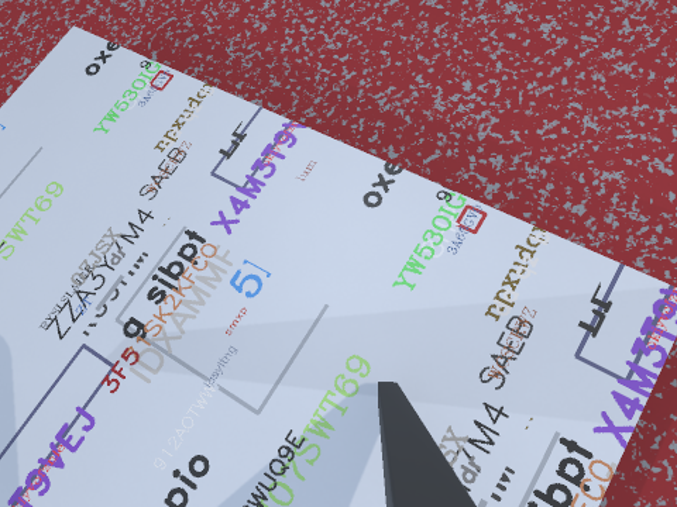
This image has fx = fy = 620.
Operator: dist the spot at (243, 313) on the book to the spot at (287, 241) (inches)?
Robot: around 0.7 inches
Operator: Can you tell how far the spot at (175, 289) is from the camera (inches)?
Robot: around 5.6 inches
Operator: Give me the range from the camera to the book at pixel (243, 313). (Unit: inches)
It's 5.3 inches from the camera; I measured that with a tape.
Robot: 5.3 inches
